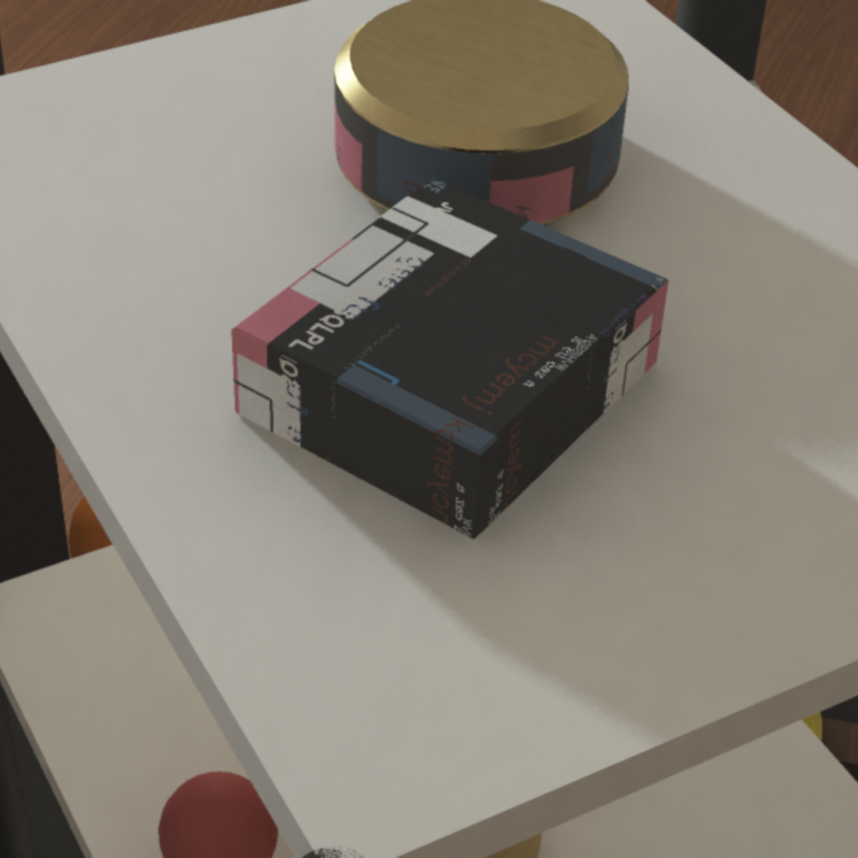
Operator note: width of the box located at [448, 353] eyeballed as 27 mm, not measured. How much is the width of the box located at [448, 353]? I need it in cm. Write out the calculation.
Distance from the camera ≈ 46.6 cm
Opposite edges: (310, 271), (593, 421)
Apparent size = √((593 - 310)² + (421 - 271)²) = 320 px
Focal length ≈ 1860 px
Physical size = distance from the camera × apparent size / focal length = 46.6 × 320 / 1860 = 8.0 cm
